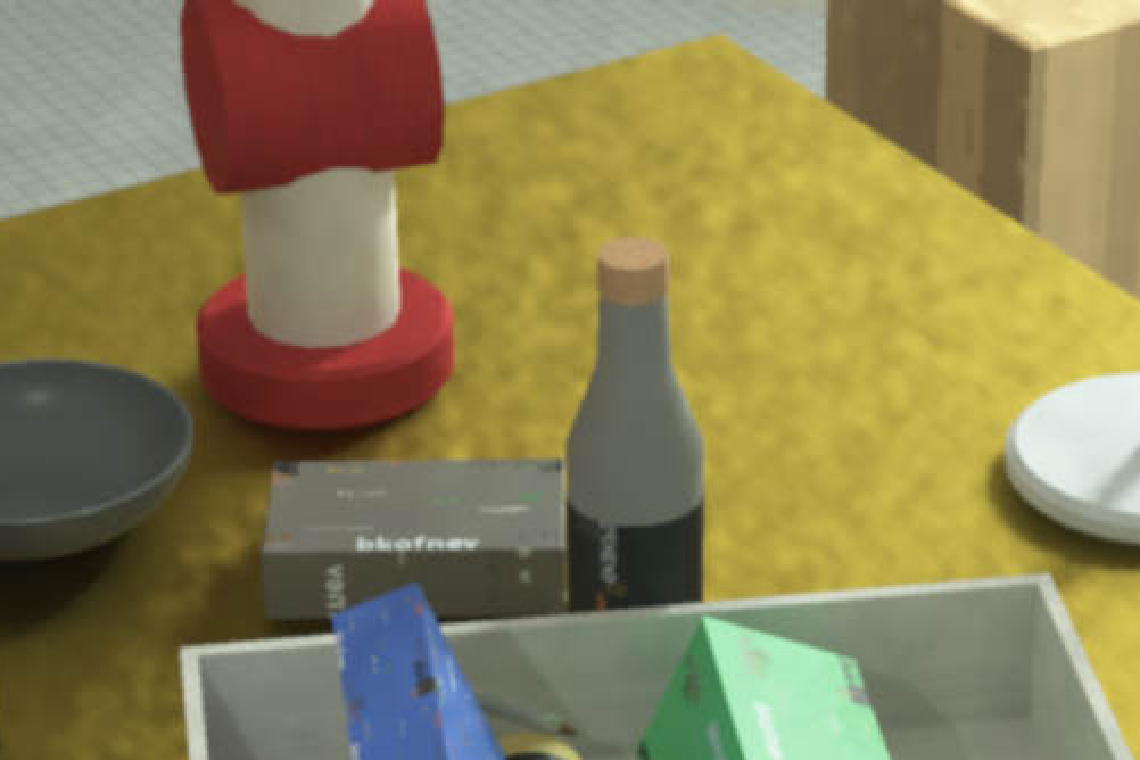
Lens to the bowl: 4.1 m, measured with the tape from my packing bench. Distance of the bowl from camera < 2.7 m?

No.

